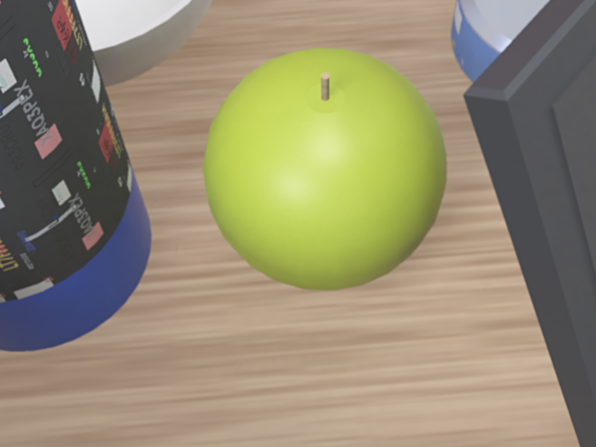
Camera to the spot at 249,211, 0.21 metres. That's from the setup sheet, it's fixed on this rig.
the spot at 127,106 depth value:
0.288 metres
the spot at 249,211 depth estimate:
0.21 metres
